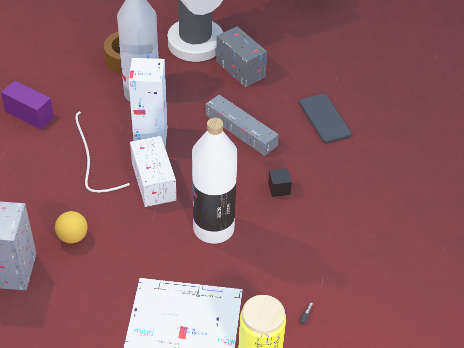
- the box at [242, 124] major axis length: 0.6 ft
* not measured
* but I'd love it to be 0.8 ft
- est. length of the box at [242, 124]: 0.6 ft
